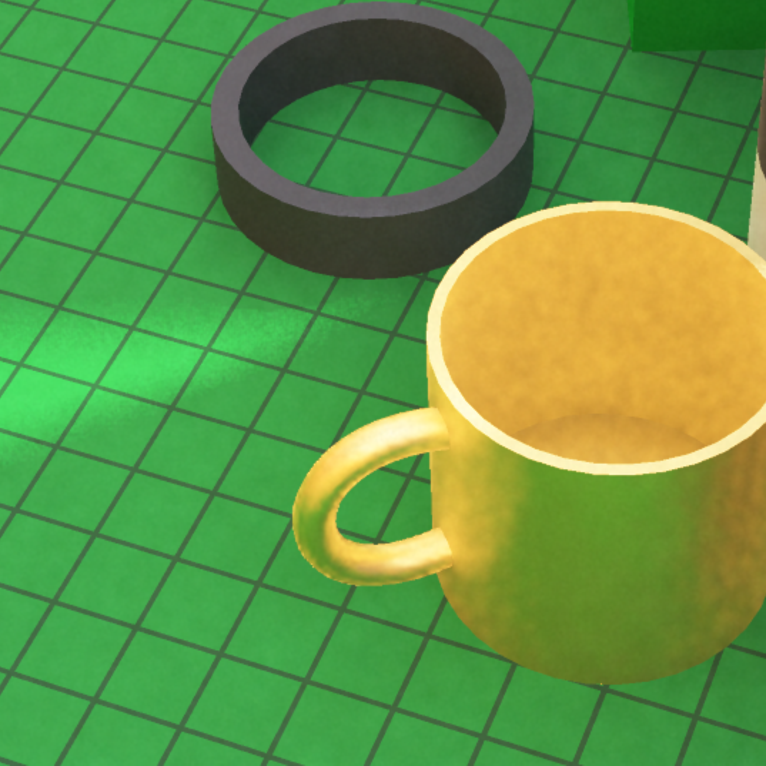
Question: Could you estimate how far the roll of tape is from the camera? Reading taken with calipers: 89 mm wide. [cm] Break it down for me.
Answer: Physical size ≈ 8.9 cm, as given
Edges: (213, 140), (532, 140)
Apparent size = 532 − 213 = 319 px
Focal length ≈ 2480 px
Depth = focal length × physical size ÷ apparent size = 2480 × 8.9 ÷ 319 = 69.2 cm
